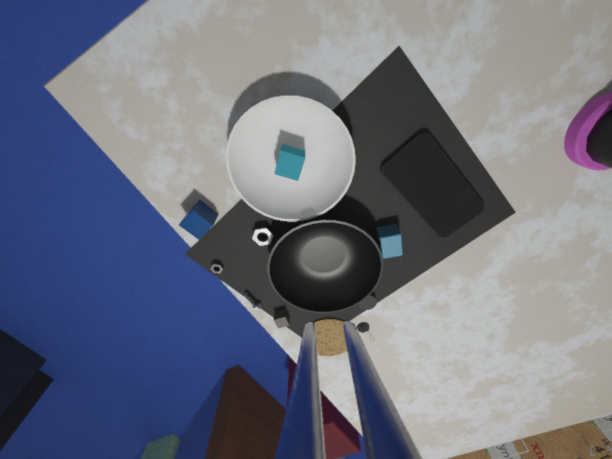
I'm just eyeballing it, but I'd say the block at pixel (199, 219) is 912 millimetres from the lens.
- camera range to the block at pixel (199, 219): 407 millimetres
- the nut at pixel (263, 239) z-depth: 452 millimetres
